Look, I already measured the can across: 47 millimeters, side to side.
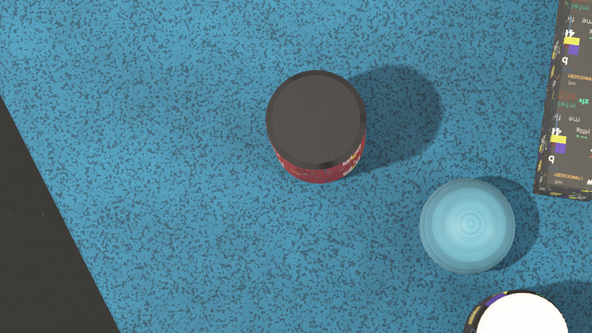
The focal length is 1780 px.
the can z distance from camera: 843 millimeters
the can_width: 47 millimeters
